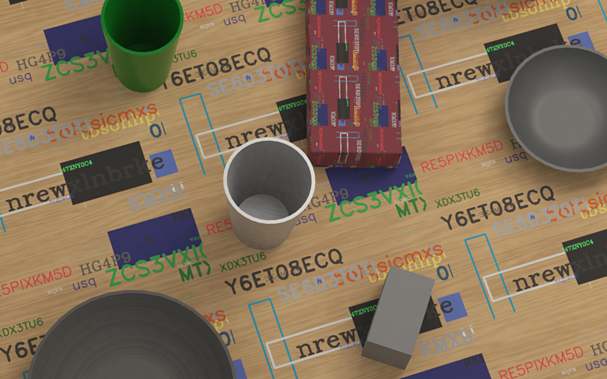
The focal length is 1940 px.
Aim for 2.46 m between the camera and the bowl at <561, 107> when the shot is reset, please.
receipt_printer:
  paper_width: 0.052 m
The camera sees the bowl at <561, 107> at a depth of 1.87 m.
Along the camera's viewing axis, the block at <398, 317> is 1.73 m out.
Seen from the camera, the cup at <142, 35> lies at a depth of 1.84 m.
